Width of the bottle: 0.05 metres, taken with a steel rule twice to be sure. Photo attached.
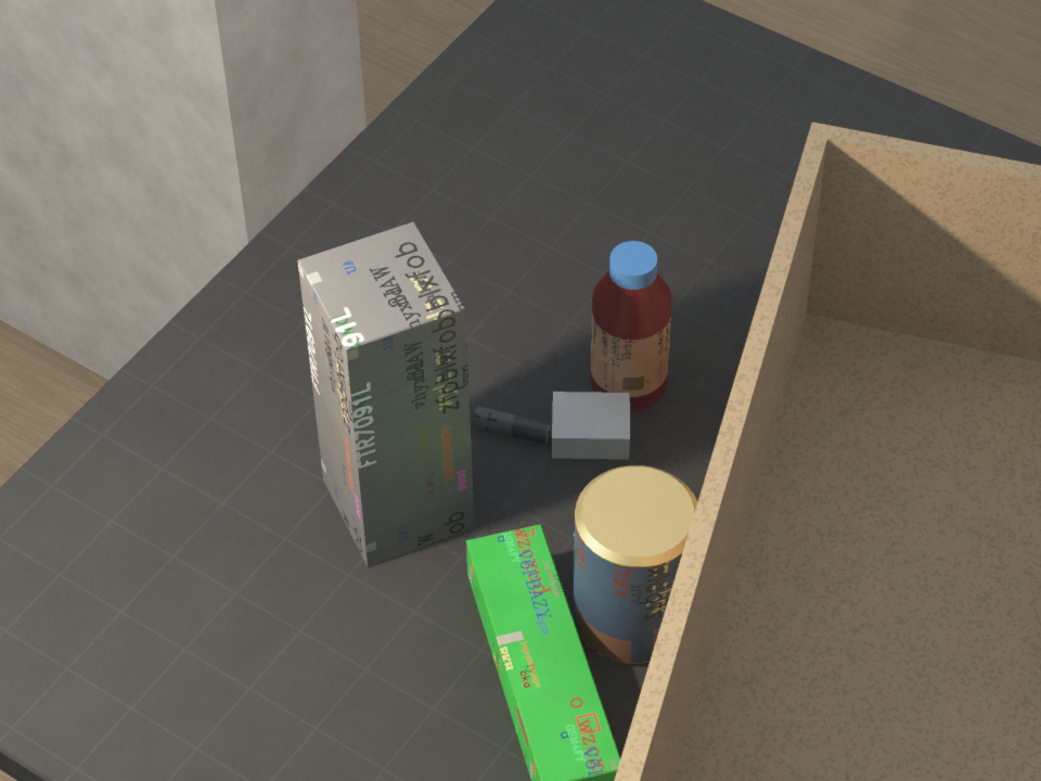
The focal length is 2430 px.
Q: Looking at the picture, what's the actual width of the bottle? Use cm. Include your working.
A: True size = 5.0 cm (from the question)
Answer: 5.0 cm
